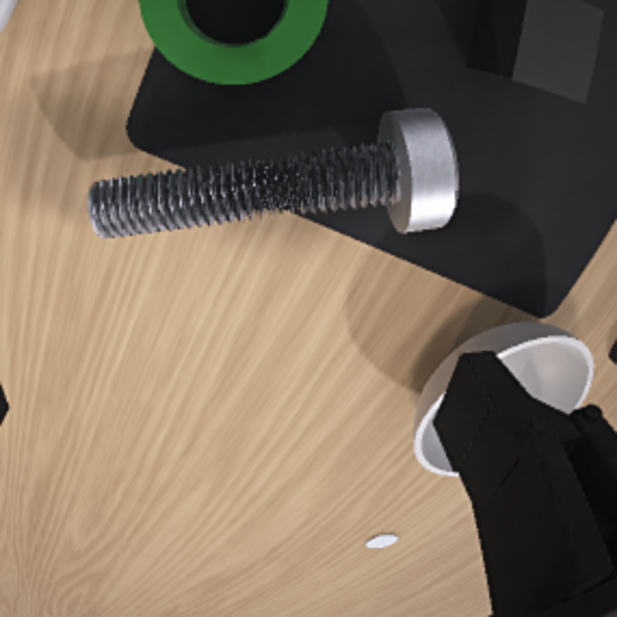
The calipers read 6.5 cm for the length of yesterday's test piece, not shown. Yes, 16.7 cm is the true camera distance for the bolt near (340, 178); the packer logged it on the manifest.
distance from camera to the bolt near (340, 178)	16.7 cm
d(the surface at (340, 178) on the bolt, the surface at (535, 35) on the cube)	9.7 cm
